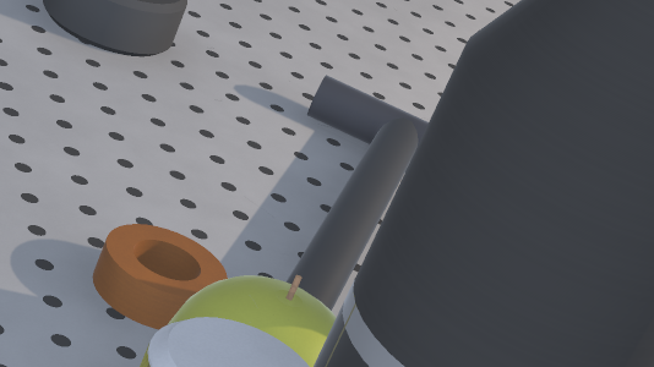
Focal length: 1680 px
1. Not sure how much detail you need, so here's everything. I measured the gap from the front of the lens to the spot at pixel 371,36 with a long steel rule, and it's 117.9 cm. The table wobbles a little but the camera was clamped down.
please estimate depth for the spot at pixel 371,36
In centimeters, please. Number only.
117.9
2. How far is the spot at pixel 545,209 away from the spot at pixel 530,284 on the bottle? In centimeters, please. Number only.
2
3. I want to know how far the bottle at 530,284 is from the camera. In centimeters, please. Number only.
43.1
